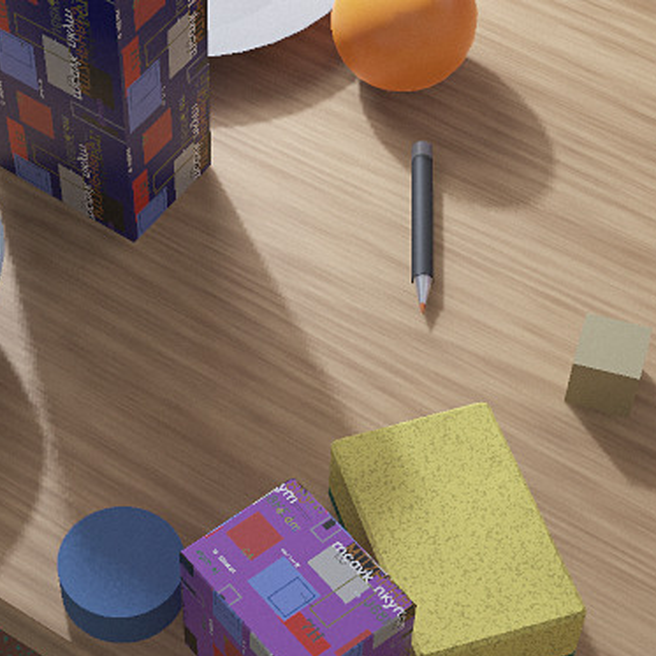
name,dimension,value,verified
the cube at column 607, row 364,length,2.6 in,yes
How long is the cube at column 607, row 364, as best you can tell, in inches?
2.6 in.
